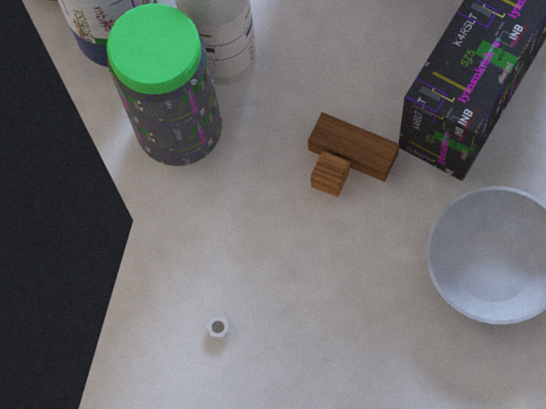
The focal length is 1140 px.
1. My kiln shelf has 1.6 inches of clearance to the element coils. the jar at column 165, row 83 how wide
2.7 inches.
